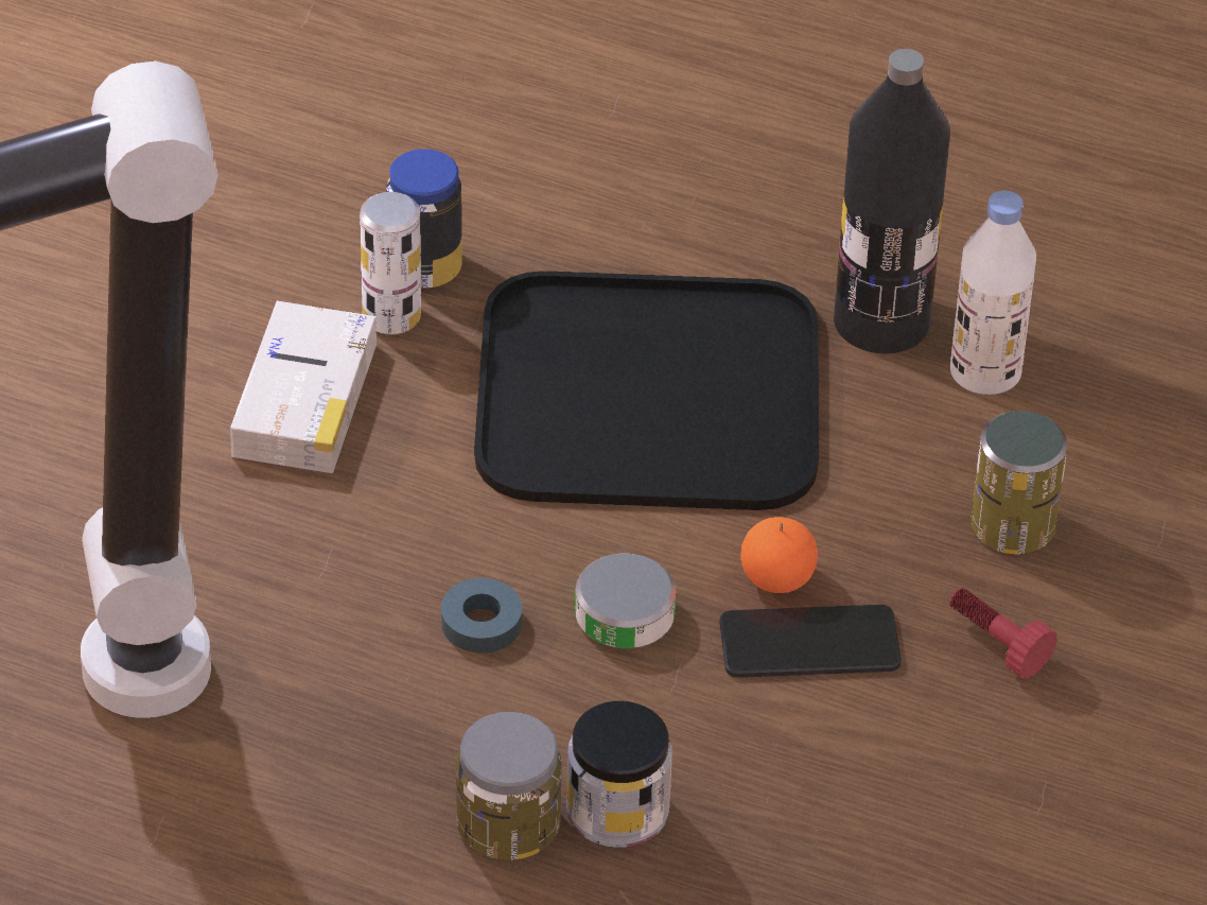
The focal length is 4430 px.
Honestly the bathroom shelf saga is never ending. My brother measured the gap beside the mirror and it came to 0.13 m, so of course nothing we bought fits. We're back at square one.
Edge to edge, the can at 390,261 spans 0.05 m.
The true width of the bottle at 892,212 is 0.09 m.
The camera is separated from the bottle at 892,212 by 3.87 m.
